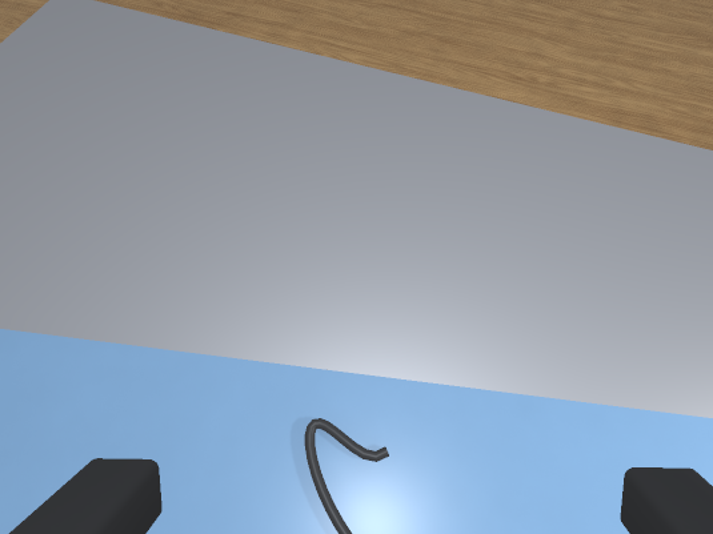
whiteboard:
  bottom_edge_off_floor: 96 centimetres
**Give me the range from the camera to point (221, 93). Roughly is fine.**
48 centimetres

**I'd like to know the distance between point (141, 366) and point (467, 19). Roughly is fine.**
167 centimetres

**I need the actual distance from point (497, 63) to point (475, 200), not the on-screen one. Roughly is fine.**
132 centimetres

